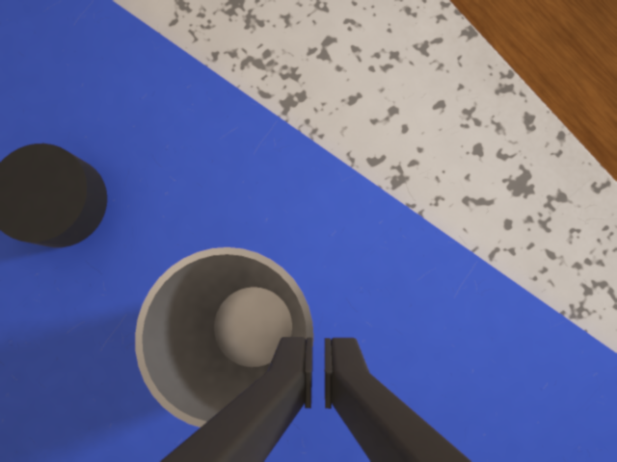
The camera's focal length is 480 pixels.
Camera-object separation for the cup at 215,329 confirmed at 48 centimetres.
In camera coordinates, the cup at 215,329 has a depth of 48 centimetres.
